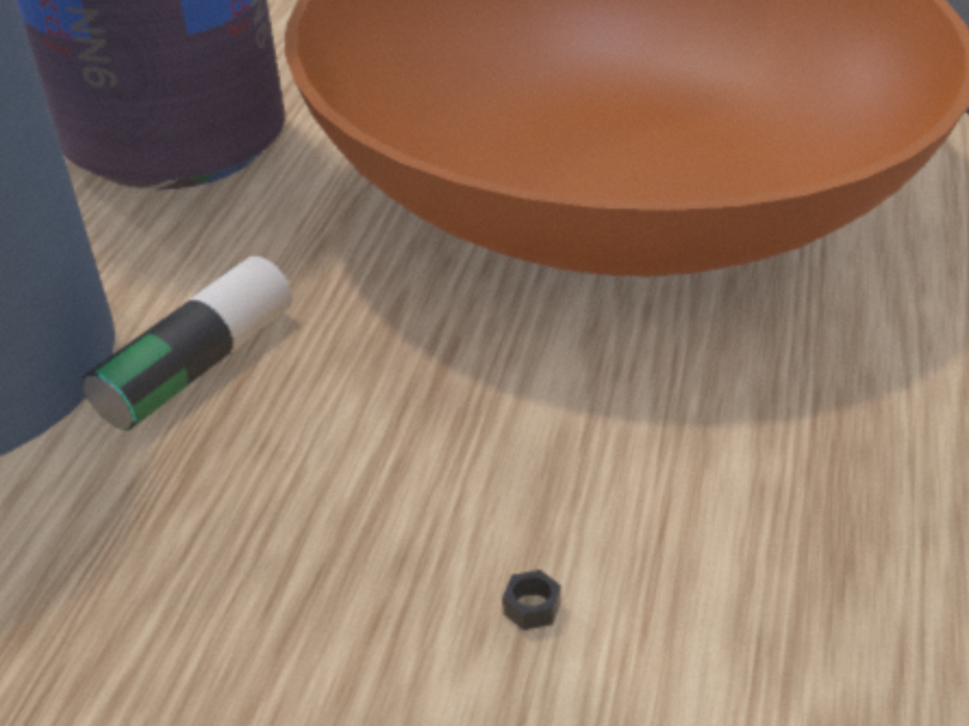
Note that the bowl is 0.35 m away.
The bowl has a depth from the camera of 0.35 m.
